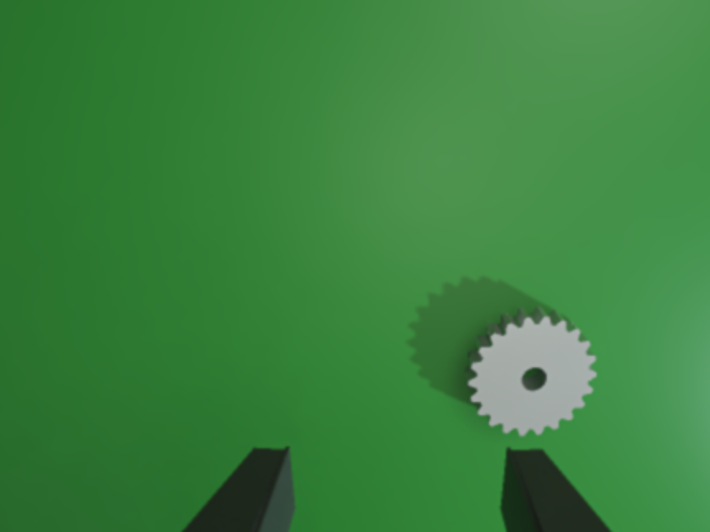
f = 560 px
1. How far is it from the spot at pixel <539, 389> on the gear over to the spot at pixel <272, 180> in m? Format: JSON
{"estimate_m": 0.135}
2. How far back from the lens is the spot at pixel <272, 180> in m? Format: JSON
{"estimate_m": 0.214}
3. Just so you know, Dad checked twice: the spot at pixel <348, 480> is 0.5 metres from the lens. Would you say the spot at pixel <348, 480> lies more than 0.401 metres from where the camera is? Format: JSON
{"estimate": true}
